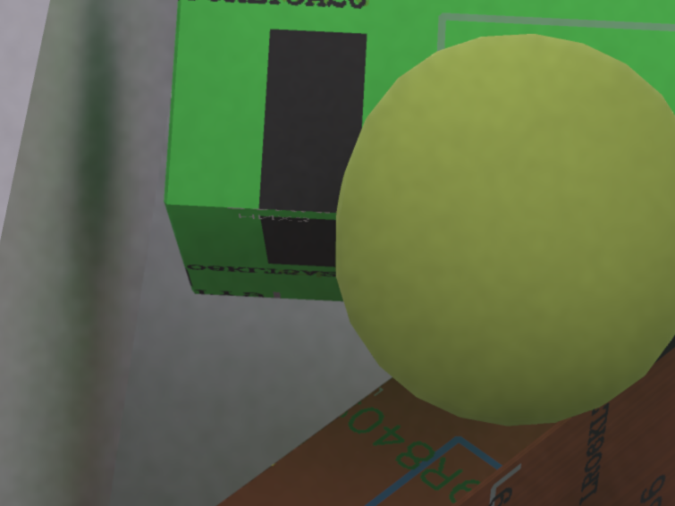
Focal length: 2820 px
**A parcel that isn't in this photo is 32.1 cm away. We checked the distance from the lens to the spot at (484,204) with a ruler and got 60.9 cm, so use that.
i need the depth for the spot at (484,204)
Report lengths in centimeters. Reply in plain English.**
From what you told me, 60.9 cm.

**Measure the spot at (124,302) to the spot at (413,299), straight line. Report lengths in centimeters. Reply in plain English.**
27.7 cm

